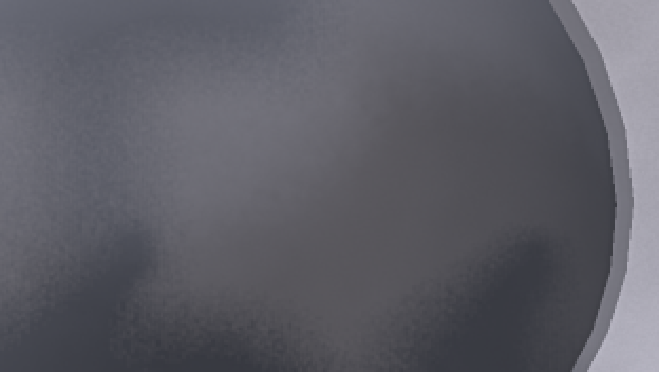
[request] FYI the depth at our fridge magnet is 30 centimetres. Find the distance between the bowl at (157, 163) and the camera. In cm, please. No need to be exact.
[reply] Roughly 20 centimetres
